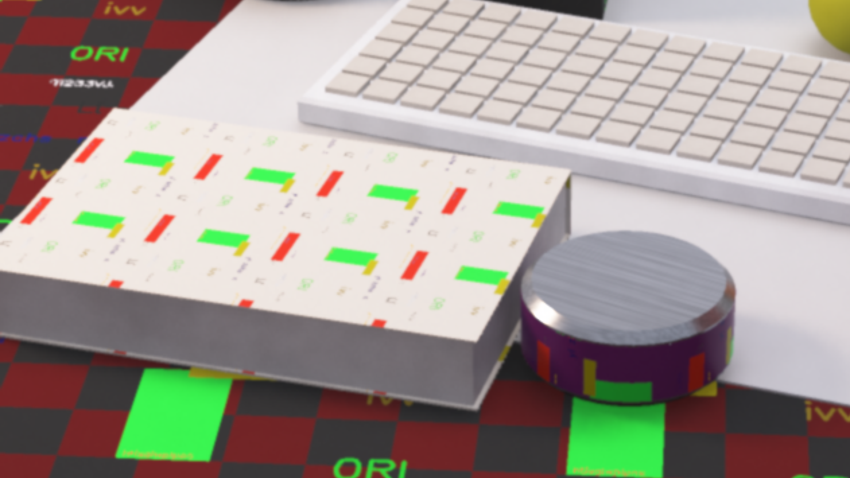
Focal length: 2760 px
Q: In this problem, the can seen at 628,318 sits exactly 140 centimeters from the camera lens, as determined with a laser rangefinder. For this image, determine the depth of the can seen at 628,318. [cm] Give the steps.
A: Distance from the camera ≈ 140.0 cm (as stated)
So the depth is 140.0 cm.
